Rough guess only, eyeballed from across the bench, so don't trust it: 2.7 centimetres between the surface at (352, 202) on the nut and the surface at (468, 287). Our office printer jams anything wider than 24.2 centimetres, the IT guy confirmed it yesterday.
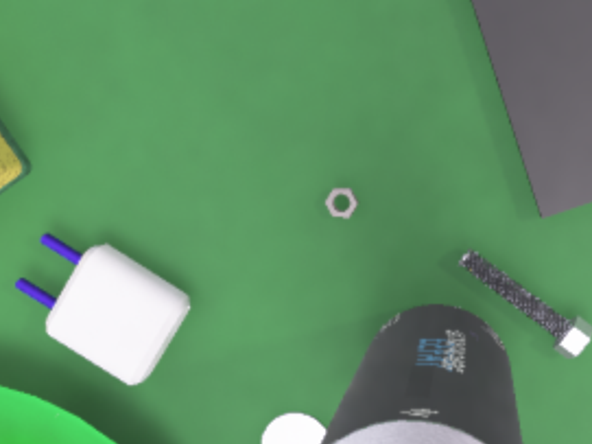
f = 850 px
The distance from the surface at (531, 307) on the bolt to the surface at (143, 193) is 14.3 centimetres.
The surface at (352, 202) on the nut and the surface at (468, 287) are 5.1 centimetres apart.
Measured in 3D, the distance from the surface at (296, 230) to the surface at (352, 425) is 13.2 centimetres.
